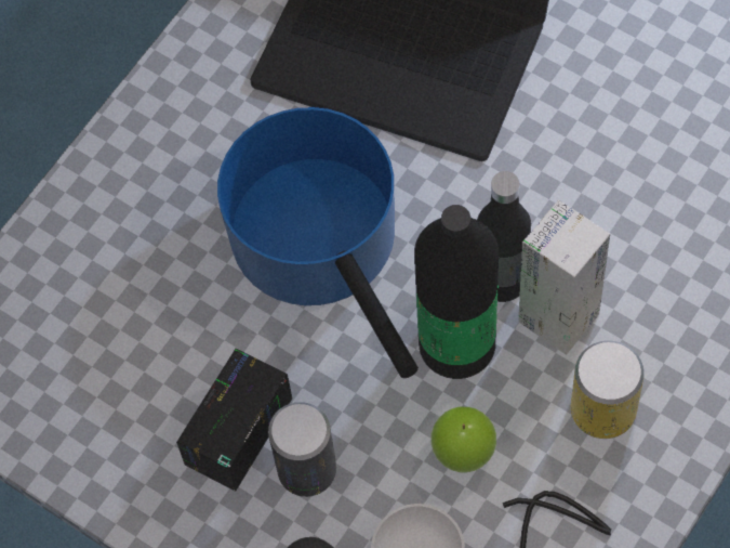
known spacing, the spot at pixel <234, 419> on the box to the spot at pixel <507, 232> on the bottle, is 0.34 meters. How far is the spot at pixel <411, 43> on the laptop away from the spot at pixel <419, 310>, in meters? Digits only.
0.4
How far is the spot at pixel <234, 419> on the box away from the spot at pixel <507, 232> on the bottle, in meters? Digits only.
0.34
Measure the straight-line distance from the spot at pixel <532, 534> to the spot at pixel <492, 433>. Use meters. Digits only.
0.11
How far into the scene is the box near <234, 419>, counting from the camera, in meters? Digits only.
2.12
